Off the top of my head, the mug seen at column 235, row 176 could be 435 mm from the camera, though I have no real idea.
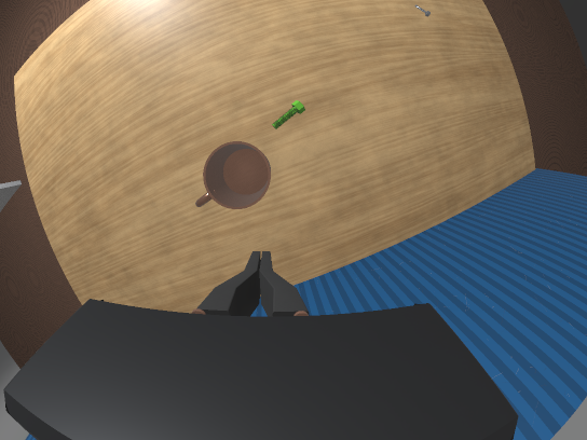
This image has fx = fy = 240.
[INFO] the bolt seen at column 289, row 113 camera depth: 349 mm
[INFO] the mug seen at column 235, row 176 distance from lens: 375 mm
